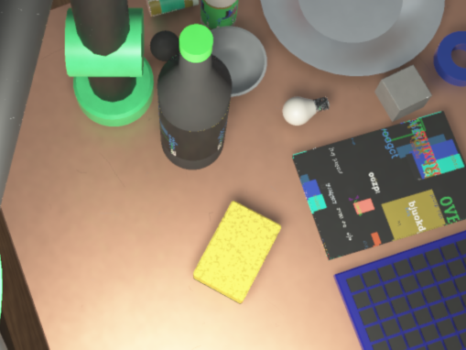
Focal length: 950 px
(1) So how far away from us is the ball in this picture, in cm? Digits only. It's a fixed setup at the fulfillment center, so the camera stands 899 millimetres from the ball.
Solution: 89.9
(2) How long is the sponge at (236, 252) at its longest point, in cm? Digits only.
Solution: 7.9
